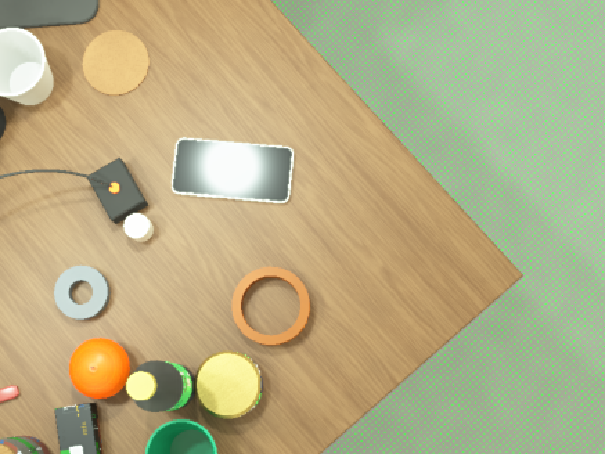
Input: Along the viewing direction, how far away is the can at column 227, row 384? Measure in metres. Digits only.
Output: 1.27
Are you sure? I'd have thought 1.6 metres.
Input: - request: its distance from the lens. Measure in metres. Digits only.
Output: 1.27
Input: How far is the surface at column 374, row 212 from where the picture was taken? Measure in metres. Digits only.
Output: 1.34
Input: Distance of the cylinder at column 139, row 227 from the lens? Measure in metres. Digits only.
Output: 1.31
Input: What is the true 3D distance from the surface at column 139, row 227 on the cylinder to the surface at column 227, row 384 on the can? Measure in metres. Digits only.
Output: 0.23
